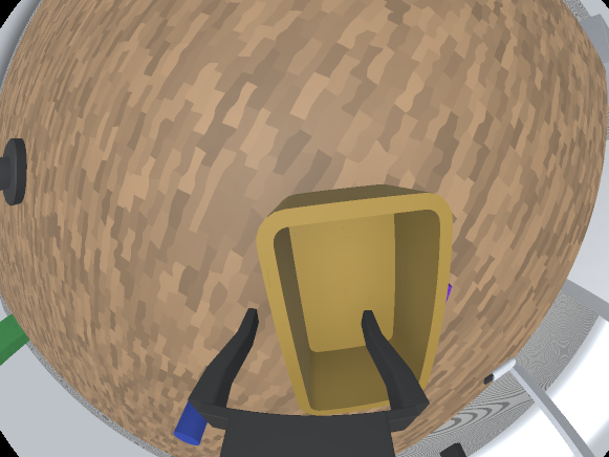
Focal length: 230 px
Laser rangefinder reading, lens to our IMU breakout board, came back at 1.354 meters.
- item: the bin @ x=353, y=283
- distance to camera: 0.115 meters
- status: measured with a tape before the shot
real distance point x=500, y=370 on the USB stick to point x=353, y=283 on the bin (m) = 0.198
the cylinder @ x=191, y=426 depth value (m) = 0.114
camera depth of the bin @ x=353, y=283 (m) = 0.115
